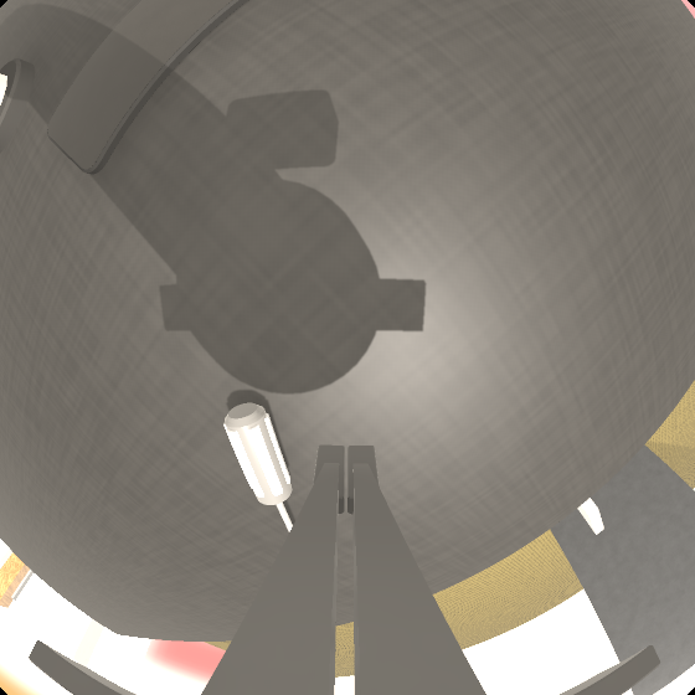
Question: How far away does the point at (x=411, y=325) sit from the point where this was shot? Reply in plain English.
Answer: The range from the camera to the point at (x=411, y=325) is 13.4 cm.

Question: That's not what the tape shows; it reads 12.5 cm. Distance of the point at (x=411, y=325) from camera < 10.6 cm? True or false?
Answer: false

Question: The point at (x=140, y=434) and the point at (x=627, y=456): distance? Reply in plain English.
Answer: The direct distance between the point at (x=140, y=434) and the point at (x=627, y=456) works out to 35 cm.

